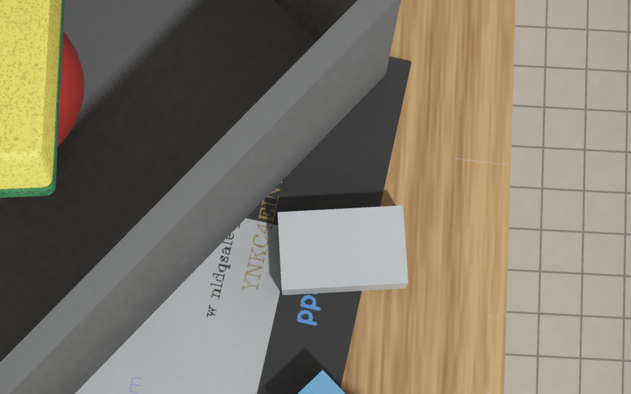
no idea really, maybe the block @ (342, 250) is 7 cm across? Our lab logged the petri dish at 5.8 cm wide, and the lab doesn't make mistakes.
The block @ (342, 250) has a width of 4 cm.
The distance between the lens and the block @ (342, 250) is 68 cm.
